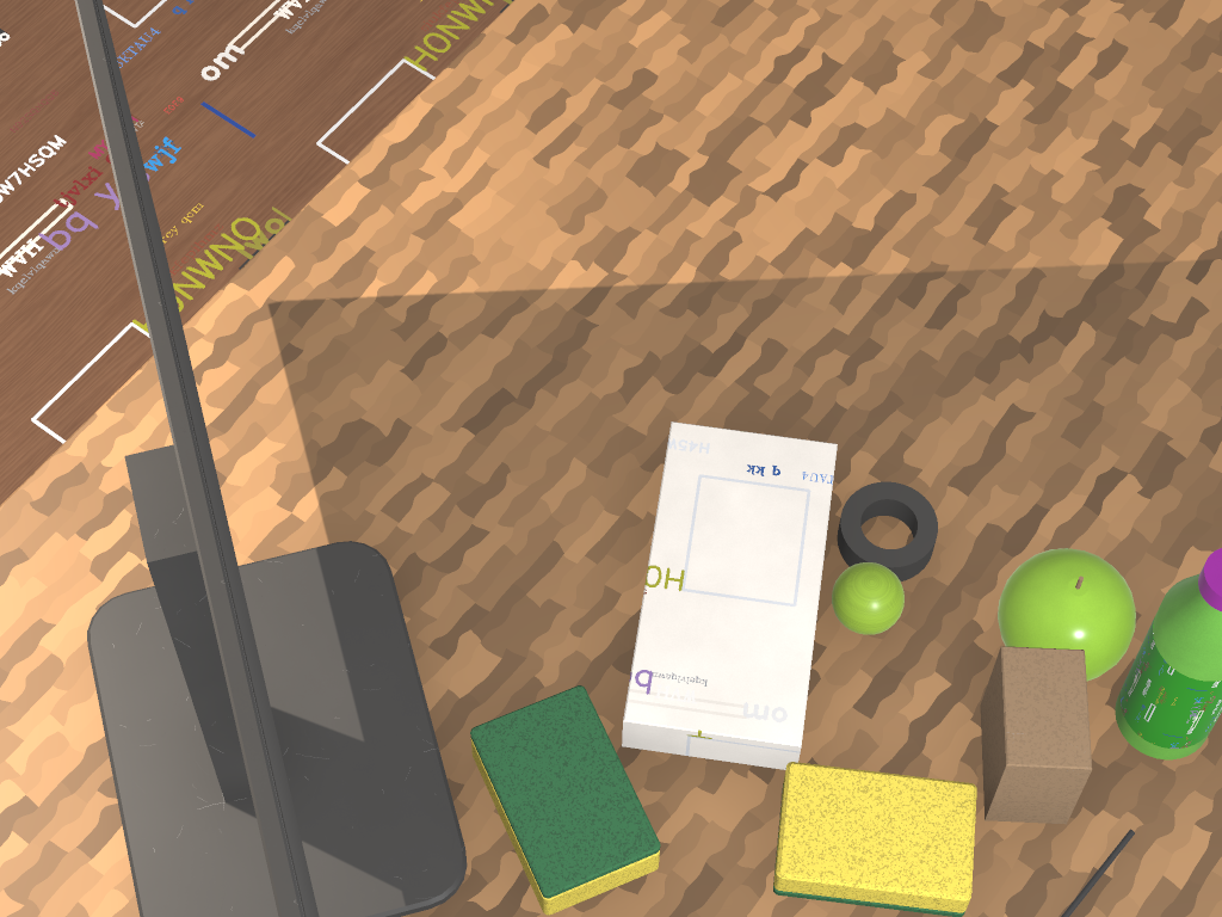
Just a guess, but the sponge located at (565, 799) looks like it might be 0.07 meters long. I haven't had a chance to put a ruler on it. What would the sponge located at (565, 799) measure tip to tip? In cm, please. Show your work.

Depth ≈ 125.6 cm
Endpoints: (524, 707), (607, 890)
Size in the image = √((607 − 524)² + (890 − 707)²) = 201 px
Focal length ≈ 2410 px
Physical size = depth × size in the image / focal length = 125.6 × 201 / 2410 = 10.5 cm
